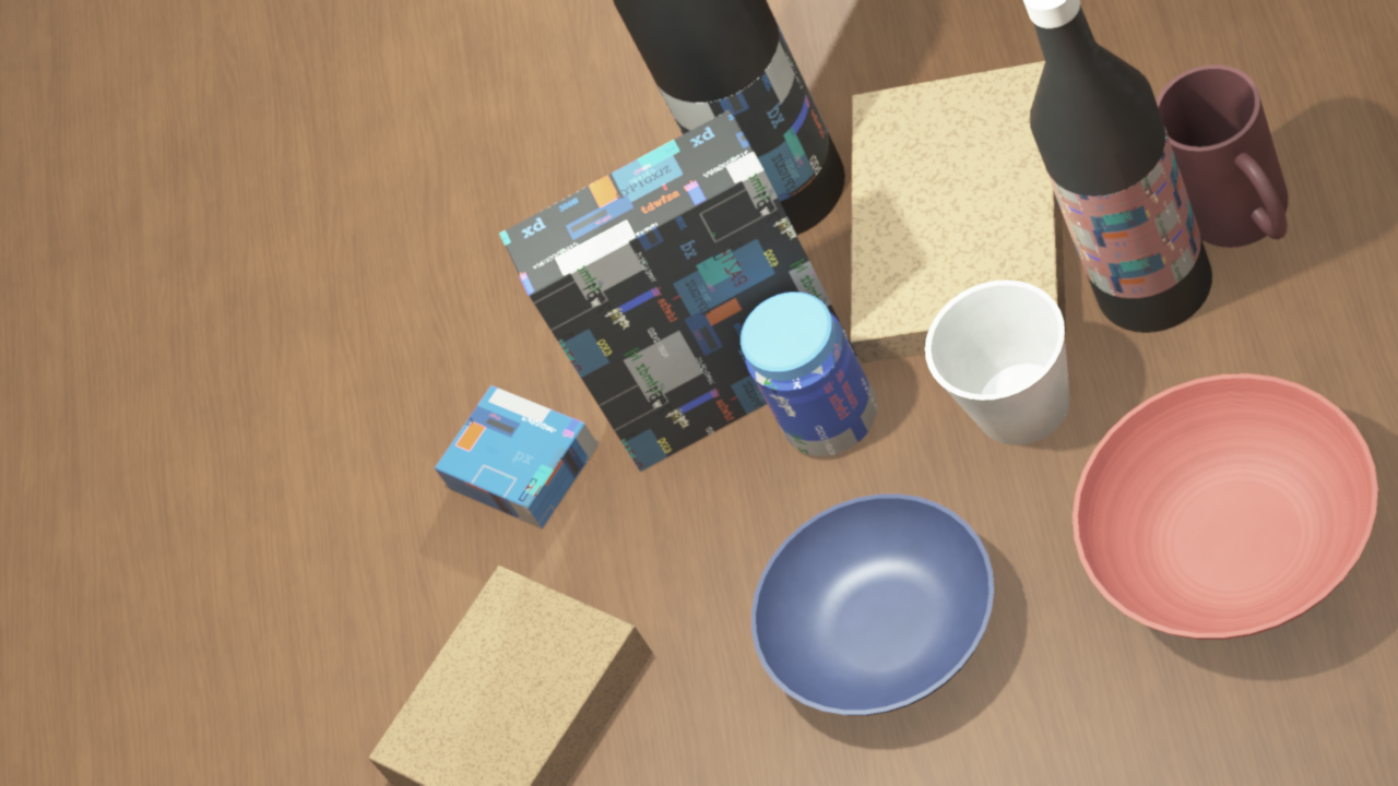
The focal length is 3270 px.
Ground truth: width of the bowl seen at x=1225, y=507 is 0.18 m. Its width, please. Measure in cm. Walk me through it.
Real size ≈ 18.0 cm (given)
Answer: 18.0 cm
